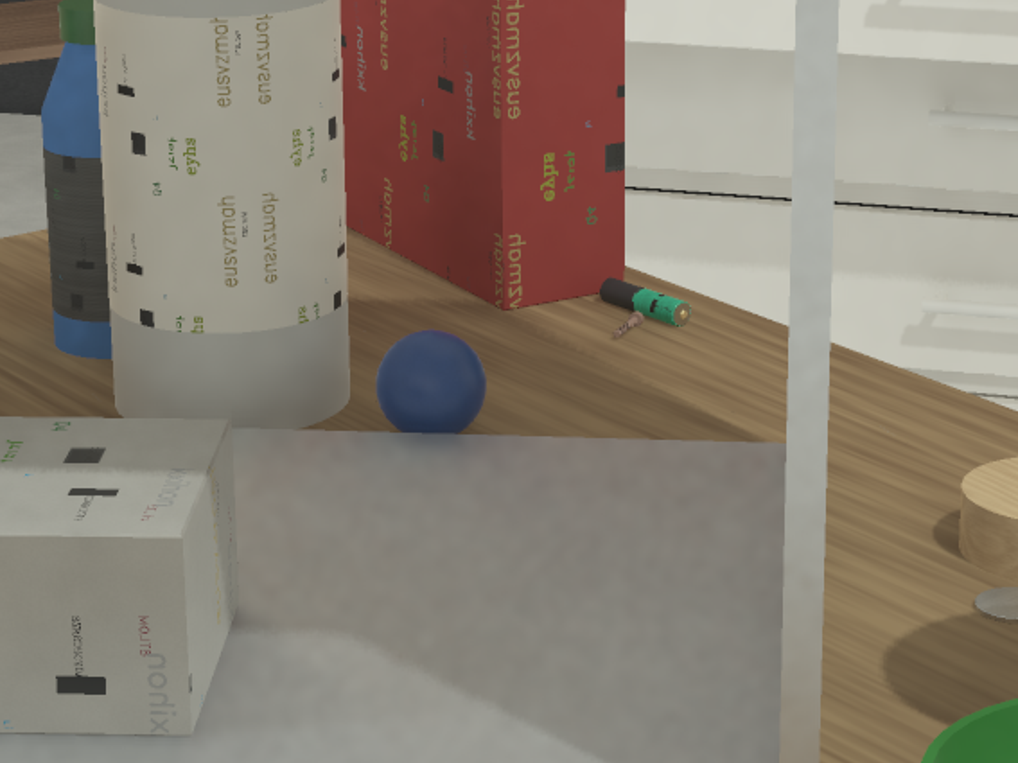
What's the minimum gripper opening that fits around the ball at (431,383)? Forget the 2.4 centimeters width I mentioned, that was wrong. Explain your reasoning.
Depth ~ 109.1 cm
Endpoints: (376, 382), (485, 382)
Span in pixels = 485 - 376 = 109 px
Focal length ~ 3070 px
Real span = depth * span in pixels / focal length = 109.1 * 109 / 3070 = 3.9 cm
